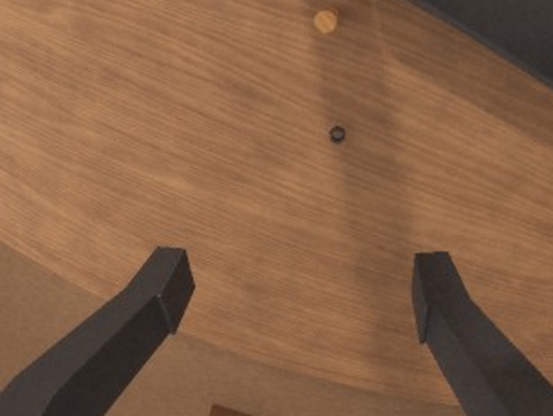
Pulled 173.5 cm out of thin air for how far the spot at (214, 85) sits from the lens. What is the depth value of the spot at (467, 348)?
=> Estimated at 8.4 cm.
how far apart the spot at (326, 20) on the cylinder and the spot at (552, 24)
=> Somewhere around 24.1 cm.
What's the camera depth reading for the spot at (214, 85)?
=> Somewhere near 43.5 cm.
